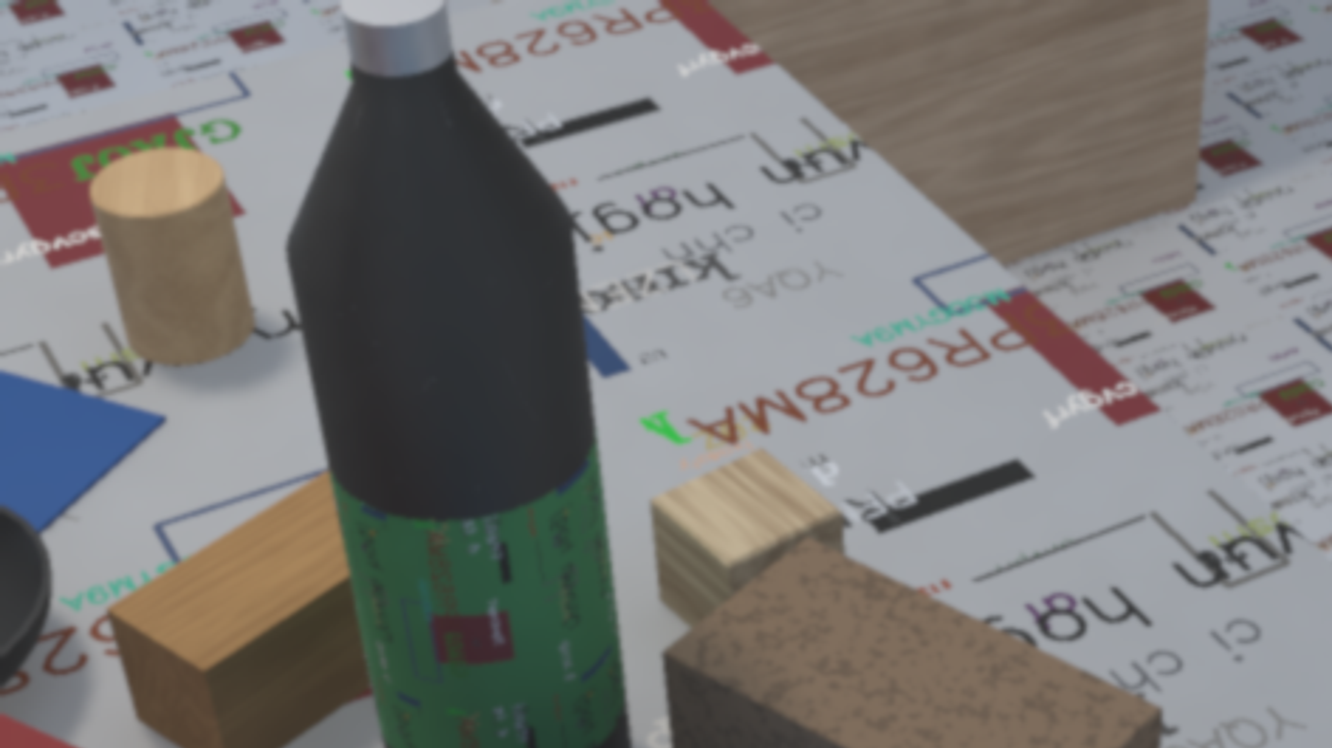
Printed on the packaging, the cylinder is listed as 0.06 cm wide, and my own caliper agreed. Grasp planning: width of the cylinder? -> That 0.06 cm doesn't fit this picture. I'd estimate 0.06 metres.
